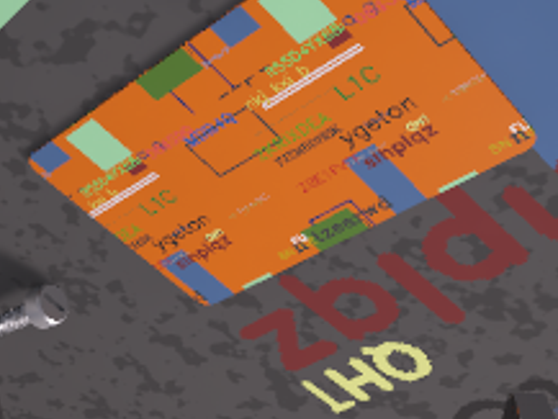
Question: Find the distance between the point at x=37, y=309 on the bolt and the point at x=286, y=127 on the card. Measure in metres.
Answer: 0.076 metres.

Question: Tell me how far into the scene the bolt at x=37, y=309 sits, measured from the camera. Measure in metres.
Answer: 0.199 metres.

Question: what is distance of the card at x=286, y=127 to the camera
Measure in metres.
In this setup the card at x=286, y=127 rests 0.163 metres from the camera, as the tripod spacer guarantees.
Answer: 0.163 metres.

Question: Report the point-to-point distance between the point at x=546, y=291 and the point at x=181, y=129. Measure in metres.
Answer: 0.083 metres.

